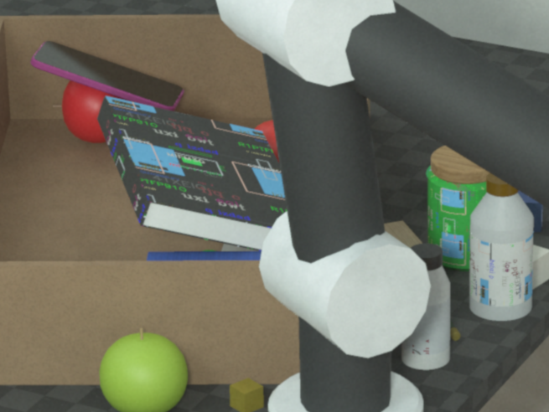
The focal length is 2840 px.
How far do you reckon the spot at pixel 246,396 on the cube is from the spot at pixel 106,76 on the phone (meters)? 0.59
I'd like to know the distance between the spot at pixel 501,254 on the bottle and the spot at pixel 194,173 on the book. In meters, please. 0.29
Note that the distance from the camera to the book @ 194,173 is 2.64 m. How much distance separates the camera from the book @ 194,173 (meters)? 2.64
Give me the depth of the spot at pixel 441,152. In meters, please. 2.73
